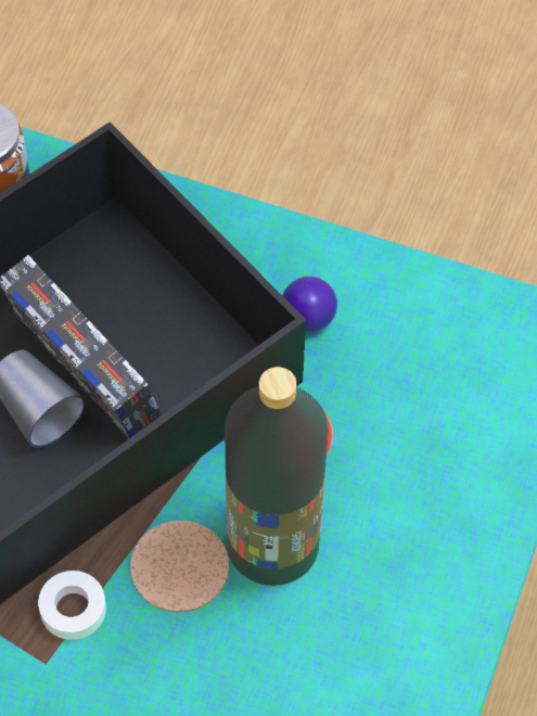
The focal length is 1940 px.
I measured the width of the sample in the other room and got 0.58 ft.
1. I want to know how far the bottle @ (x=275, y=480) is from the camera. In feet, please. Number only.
5.3
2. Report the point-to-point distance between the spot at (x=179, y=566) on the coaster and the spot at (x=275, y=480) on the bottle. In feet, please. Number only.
0.8
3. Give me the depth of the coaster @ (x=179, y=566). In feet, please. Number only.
6
